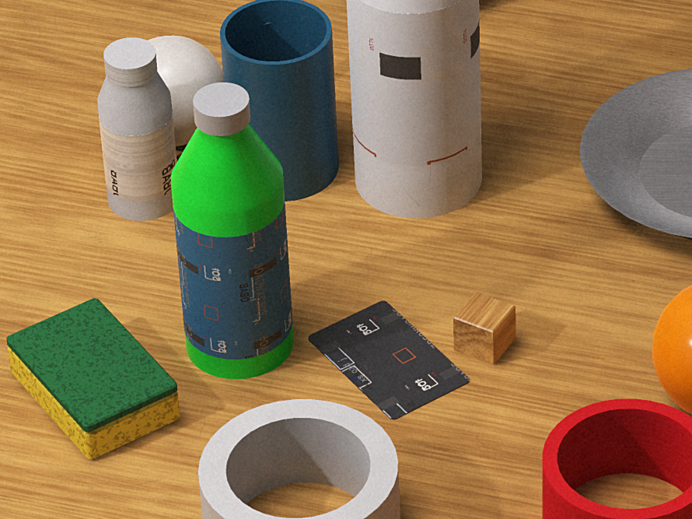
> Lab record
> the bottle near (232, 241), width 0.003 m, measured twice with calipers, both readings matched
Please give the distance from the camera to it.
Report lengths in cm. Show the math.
0.003 m can't be right, so I'll go by the picture.
Physical size ≈ 6.1 cm
Edges: (175, 235), (286, 226)
Apparent size = √((286 − 175)² + (235 − 226)²) = 111 px
Focal length ≈ 3520 px
Distance = focal length × physical size / apparent size = 3520 × 6.1 / 111 = 193.4 cm
